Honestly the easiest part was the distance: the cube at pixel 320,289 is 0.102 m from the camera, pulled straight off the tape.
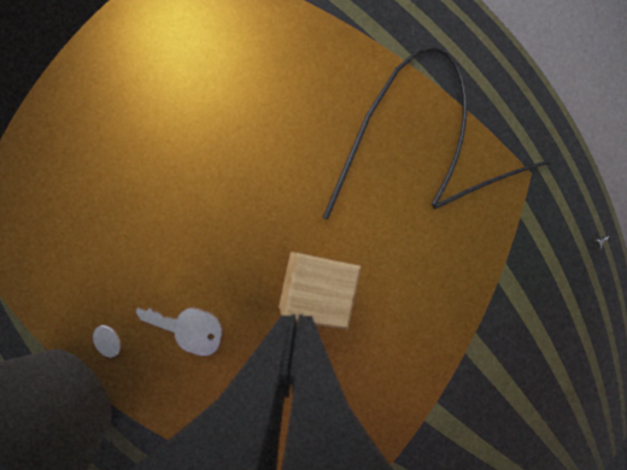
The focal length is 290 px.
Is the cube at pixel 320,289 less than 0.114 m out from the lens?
yes
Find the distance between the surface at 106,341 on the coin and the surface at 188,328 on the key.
0.045 m
